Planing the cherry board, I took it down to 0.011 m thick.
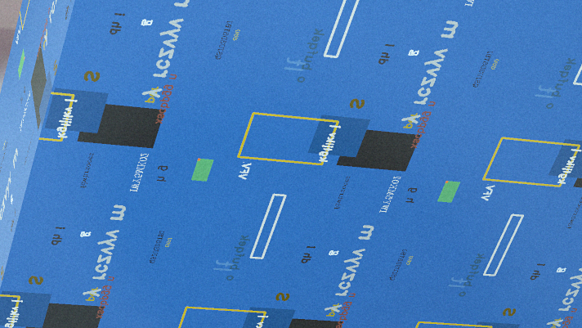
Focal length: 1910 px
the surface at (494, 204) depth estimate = 0.499 m.
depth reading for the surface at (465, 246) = 0.507 m.
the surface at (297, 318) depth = 0.513 m.
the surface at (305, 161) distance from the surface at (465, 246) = 0.058 m.
